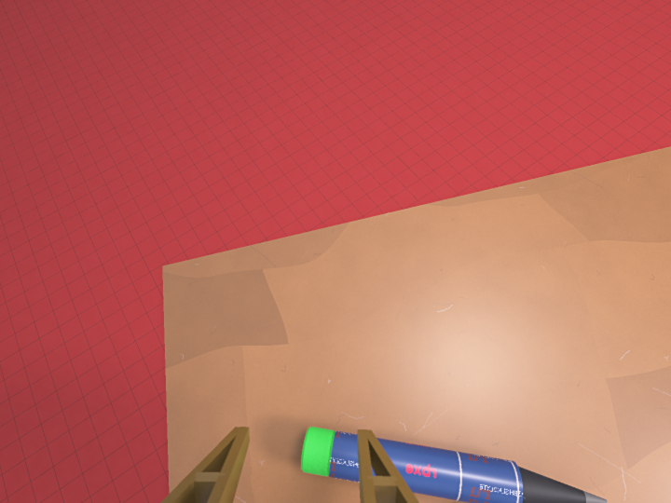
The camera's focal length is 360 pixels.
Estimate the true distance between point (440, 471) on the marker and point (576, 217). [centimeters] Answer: 16.2 cm.
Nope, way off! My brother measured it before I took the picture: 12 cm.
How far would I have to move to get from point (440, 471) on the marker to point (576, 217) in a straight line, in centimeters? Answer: 12 cm.
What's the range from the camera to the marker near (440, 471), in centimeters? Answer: 11.2 cm.
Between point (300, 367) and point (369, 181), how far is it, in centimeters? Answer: 9.1 cm.
